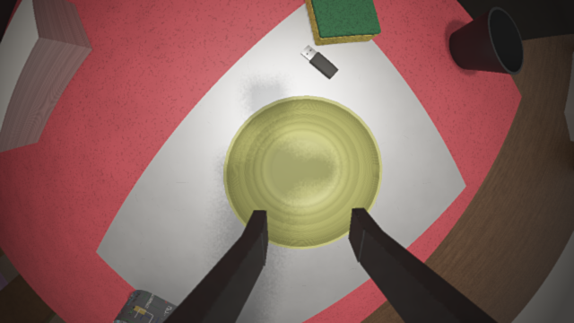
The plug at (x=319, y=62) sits 8.3 inches from the camera.
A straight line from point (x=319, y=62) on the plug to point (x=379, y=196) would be 6.6 inches long.
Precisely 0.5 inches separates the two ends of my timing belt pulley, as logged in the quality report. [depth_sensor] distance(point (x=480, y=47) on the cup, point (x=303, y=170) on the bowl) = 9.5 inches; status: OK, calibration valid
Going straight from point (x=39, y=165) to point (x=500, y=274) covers 104.9 inches.
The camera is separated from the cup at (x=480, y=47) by 6.1 inches.
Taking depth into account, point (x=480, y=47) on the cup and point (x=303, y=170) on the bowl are 9.5 inches apart.
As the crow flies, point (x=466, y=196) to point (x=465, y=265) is 55.3 inches.
